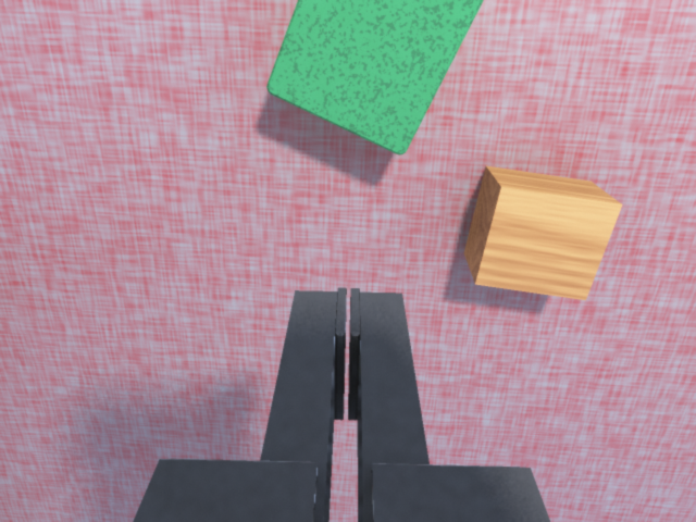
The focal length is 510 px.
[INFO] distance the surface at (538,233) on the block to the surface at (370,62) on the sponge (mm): 112
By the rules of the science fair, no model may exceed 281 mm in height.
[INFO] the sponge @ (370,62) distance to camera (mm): 218
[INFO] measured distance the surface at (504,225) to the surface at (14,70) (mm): 263
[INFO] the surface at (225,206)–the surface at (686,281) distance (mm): 268
